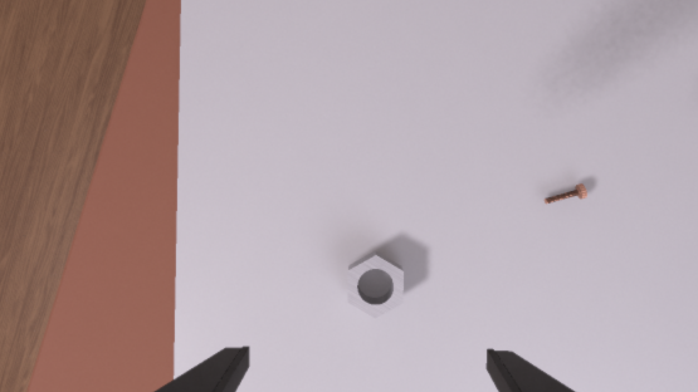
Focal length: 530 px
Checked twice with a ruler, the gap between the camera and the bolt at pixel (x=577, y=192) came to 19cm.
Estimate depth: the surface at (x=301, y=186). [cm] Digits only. 19.6
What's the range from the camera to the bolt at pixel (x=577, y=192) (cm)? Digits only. 19
